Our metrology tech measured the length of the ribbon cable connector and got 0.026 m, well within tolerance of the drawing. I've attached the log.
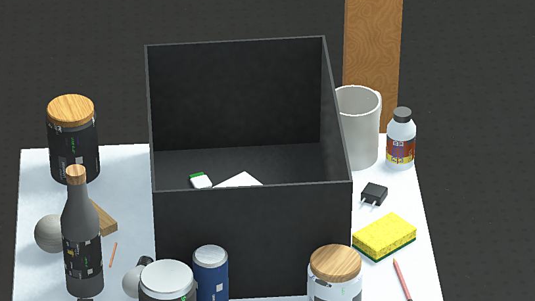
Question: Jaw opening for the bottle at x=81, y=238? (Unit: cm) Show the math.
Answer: Depth ≈ 283.3 cm
Edges: (61, 232), (99, 229)
Size in pixels = √((99 − 61)² + (232 − 229)²) = 38 px
Focal length ≈ 1840 px
Real size = depth × size in pixels ÷ focal length = 283.3 × 38 ÷ 1840 = 5.9 cm
